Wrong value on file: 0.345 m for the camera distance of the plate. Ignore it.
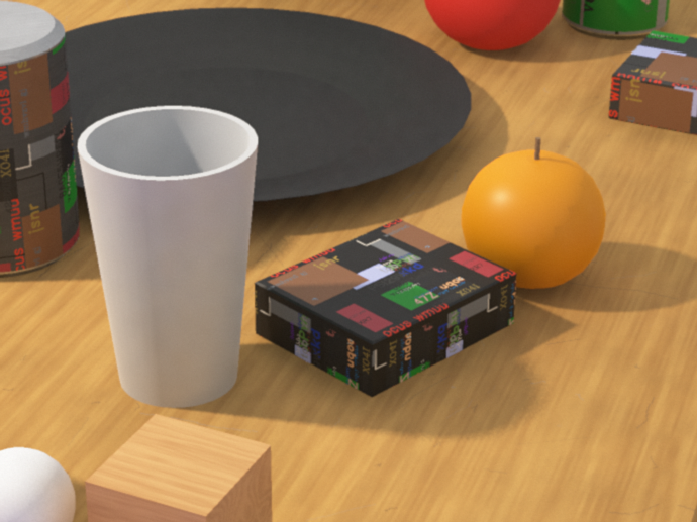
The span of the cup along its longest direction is 0.123 m.
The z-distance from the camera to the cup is 0.702 m.
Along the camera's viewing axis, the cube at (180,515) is 0.608 m out.
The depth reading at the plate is 1.038 m.
